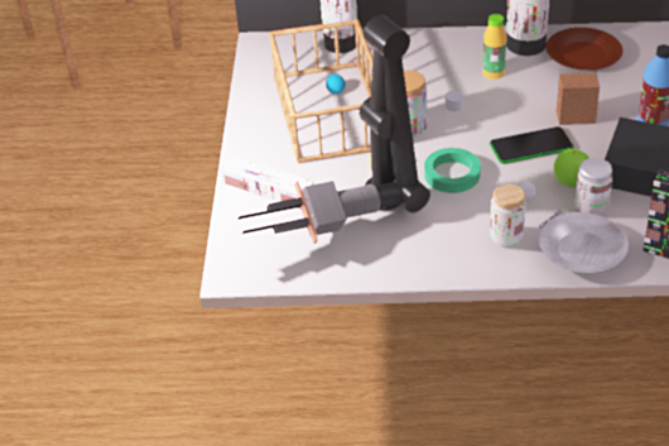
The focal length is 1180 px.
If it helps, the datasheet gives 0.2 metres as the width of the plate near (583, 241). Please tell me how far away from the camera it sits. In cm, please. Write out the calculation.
True size = 20.0 cm, as given
Opposite edges: (539, 242), (627, 242)
Size in the image = 627 - 539 = 88 px
Distance = focal length × true size / size in the image = 1180 × 20.0 / 88 = 268.2 cm
